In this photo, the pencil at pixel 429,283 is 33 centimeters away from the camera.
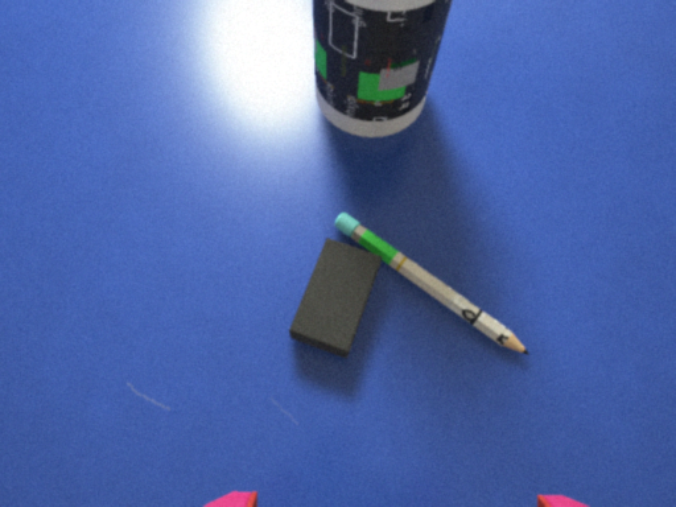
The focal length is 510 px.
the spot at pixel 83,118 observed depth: 38.5 centimeters
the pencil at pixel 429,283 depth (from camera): 33 centimeters
